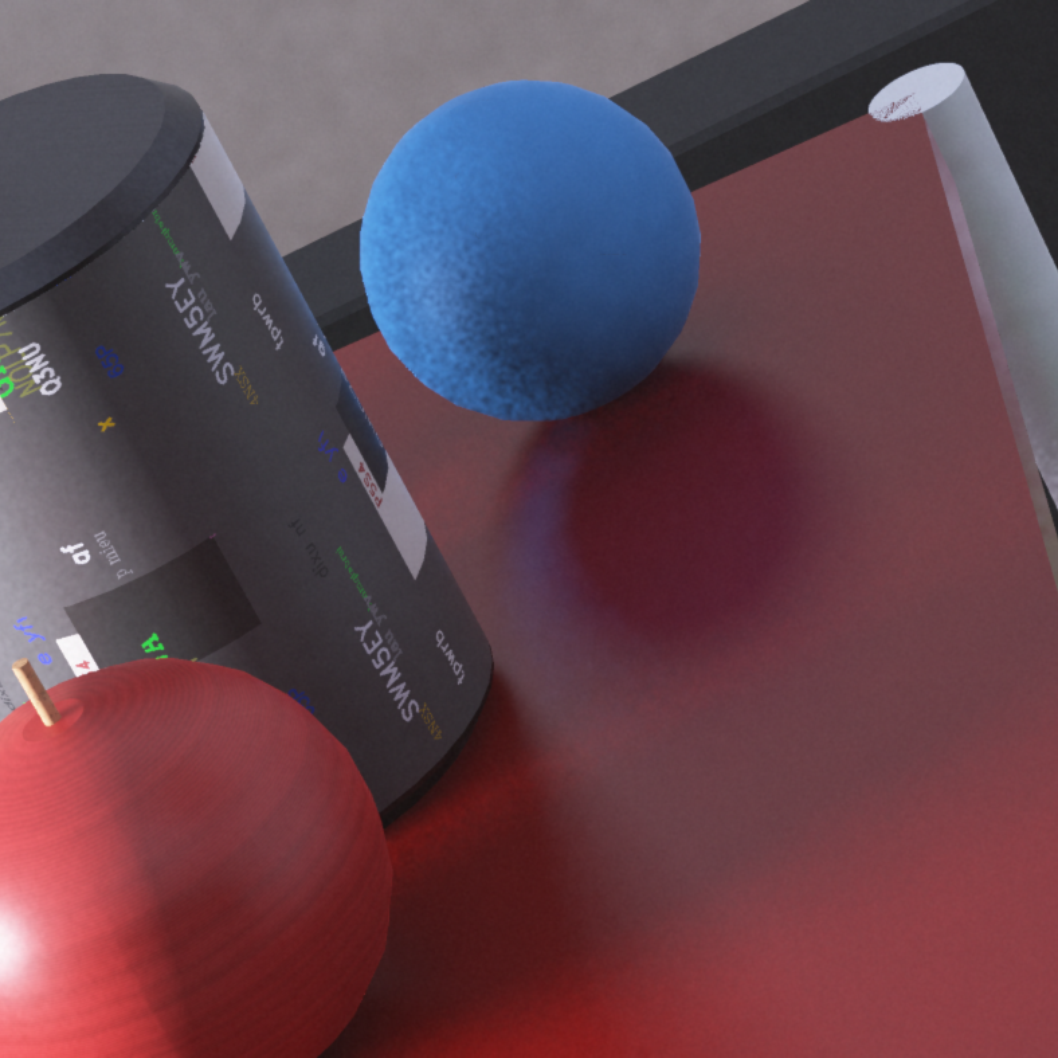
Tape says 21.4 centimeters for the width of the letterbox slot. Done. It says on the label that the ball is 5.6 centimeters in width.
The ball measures 5.6 centimeters across.
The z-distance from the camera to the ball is 93.8 centimeters.
